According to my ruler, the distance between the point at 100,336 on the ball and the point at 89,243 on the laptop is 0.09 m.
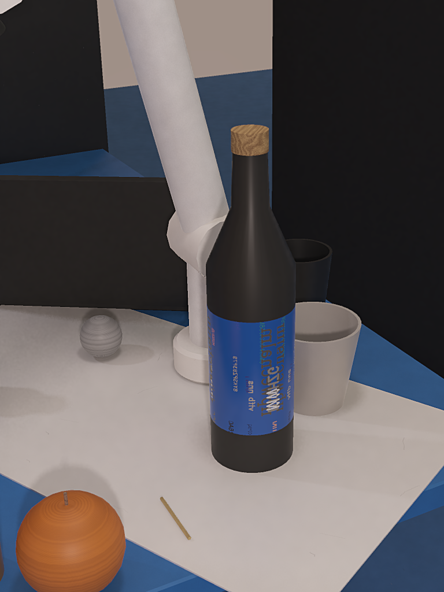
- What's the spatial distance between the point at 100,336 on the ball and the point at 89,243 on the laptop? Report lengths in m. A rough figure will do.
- 0.09 m
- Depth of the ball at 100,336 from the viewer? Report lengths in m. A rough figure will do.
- 0.7 m
